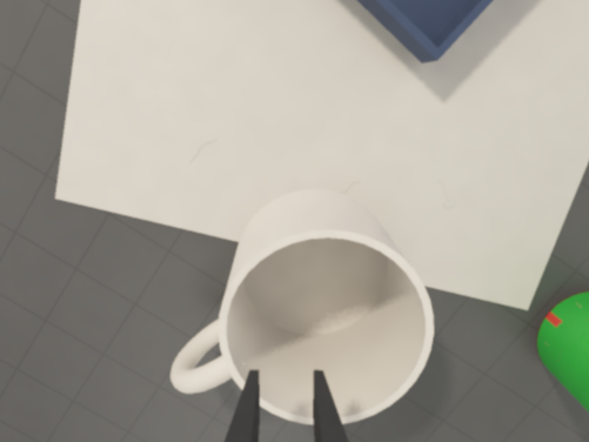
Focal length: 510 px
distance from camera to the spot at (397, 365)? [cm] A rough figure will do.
It's 21 centimeters away.
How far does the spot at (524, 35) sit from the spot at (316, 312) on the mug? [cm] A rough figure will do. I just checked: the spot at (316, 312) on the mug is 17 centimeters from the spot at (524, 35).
Straight line: 17 centimeters.
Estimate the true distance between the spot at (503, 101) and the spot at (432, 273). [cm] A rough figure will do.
Straight line: 9 centimeters.
